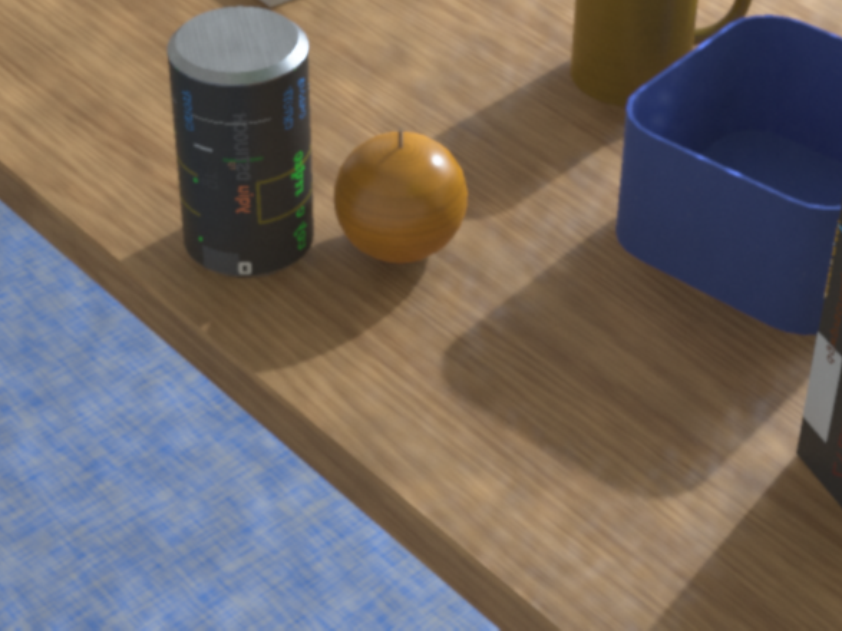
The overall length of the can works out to 13 centimeters.
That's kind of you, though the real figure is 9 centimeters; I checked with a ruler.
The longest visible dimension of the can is 9 centimeters.
